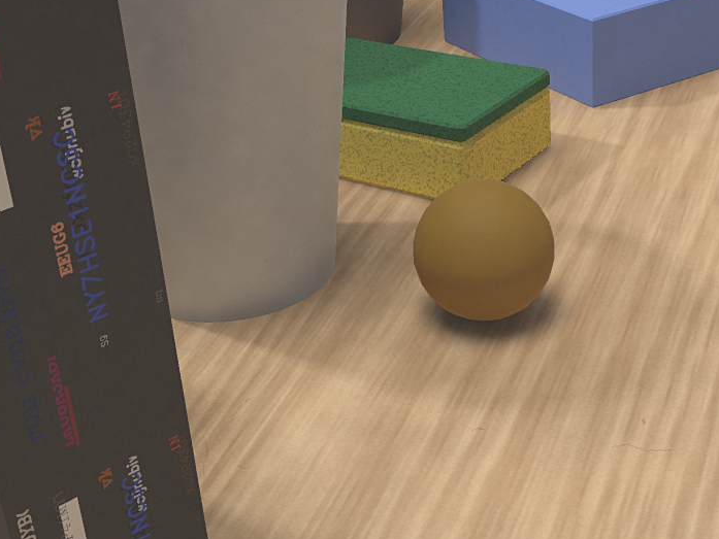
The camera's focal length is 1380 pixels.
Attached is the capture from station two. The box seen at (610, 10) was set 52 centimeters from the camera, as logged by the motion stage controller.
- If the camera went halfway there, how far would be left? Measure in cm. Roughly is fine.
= 26
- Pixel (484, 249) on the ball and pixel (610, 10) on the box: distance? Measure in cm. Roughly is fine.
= 19
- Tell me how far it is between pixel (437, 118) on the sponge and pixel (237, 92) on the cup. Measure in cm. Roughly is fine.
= 11
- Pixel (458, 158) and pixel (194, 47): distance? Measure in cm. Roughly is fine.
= 12
